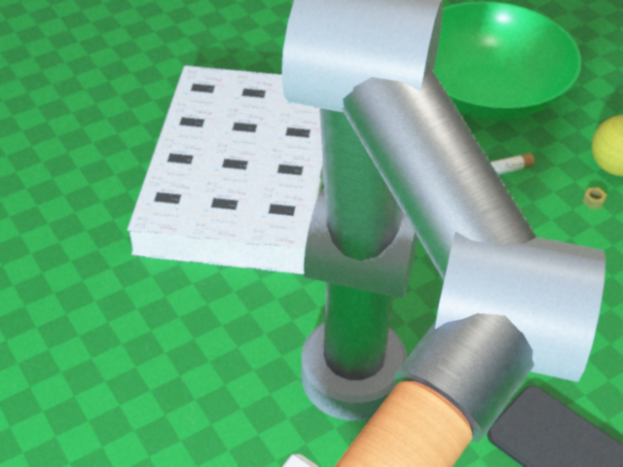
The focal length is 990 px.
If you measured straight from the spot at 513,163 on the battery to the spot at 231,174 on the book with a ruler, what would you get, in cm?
around 29.1 cm
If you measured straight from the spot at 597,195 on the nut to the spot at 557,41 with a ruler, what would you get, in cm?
around 21.3 cm
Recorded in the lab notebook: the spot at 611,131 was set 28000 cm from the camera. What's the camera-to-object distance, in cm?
Roughly 99.2 cm. The 28000 cm figure must have the wrong number or unit.
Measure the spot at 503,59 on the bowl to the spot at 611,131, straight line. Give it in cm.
around 19.9 cm
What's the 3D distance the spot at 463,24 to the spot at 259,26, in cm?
around 24.4 cm
